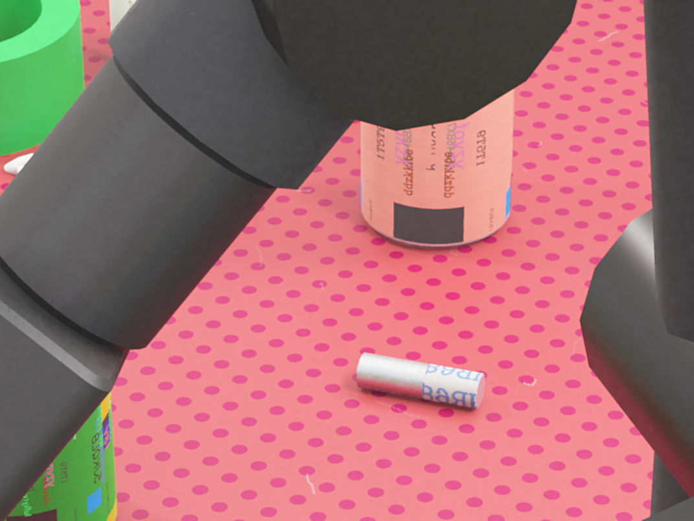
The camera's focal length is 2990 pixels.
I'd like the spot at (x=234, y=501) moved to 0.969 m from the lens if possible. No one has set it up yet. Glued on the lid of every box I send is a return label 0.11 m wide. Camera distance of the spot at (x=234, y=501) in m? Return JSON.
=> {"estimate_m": 1.144}
